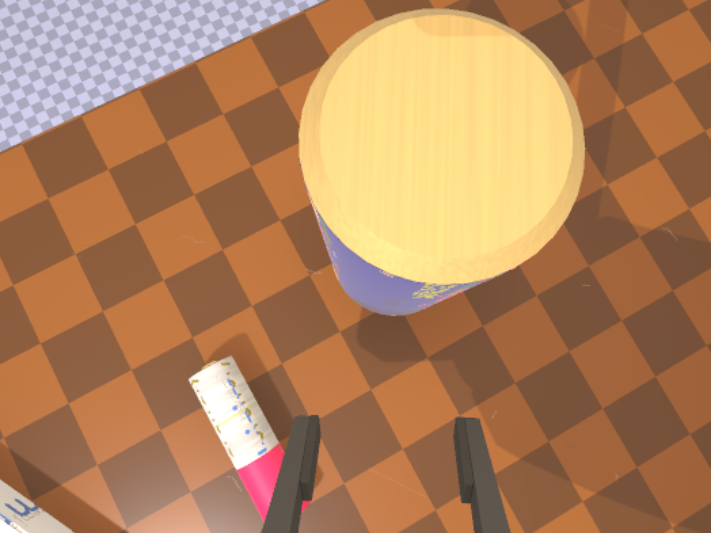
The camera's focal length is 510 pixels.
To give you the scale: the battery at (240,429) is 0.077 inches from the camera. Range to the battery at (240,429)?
Roughly 7.7 inches. The 0.077 inches figure must have the wrong number or unit.
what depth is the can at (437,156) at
3.5 inches
